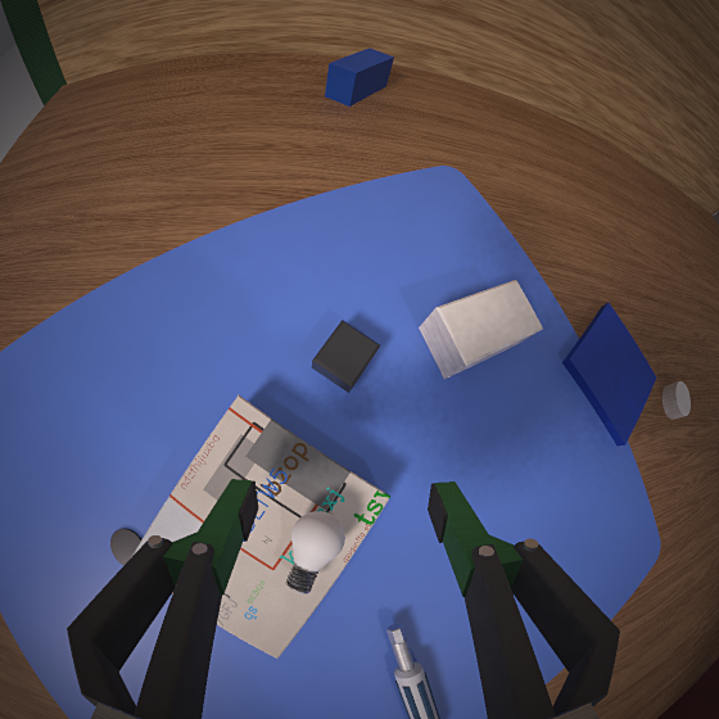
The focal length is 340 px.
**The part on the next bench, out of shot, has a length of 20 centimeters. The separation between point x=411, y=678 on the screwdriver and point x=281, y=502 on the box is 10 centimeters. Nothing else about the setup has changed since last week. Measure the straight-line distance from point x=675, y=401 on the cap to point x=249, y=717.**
I get 32.2 centimeters.

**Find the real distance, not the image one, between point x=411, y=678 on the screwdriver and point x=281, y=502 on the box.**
Straight line: 10 centimeters.

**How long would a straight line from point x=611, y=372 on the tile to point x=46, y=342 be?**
32.1 centimeters

